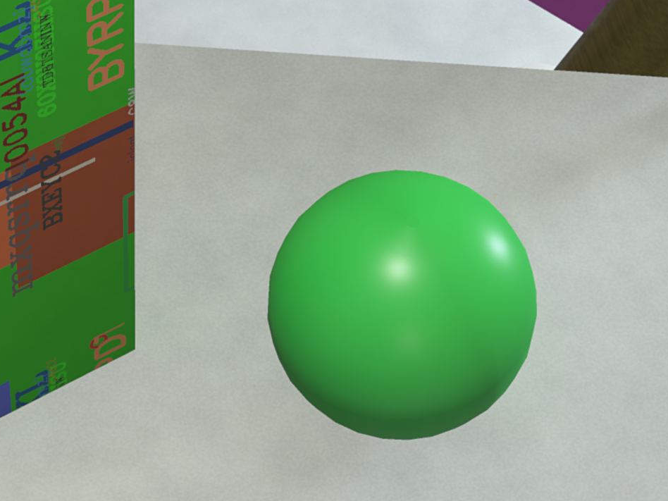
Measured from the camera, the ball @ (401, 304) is 67.8cm away.
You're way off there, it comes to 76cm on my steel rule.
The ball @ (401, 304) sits 76cm from the camera.
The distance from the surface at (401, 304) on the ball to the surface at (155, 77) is 18.1cm.
